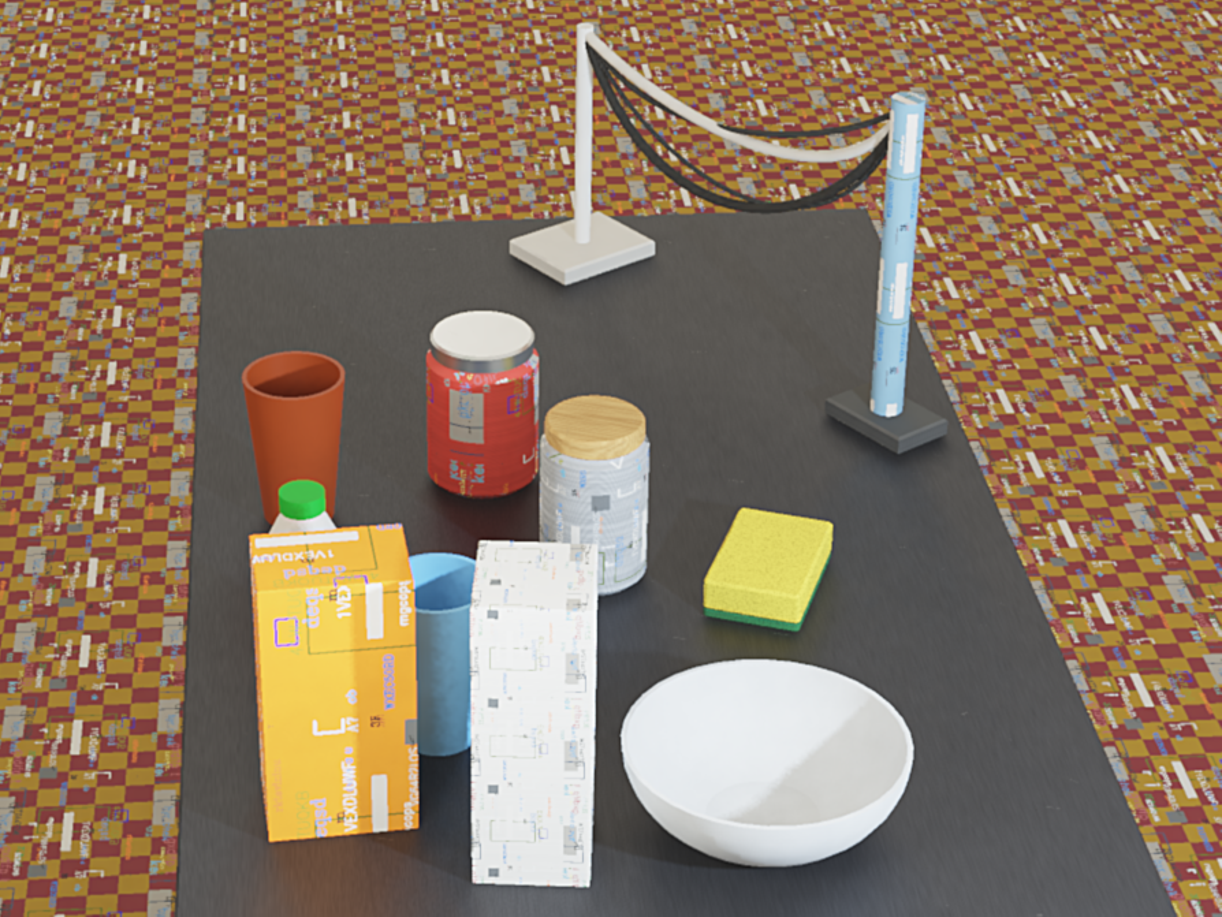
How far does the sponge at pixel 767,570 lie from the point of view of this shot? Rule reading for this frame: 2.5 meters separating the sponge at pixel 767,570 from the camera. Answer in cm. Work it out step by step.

Depth = 250.0 cm, as given
So the depth is 250.0 cm.
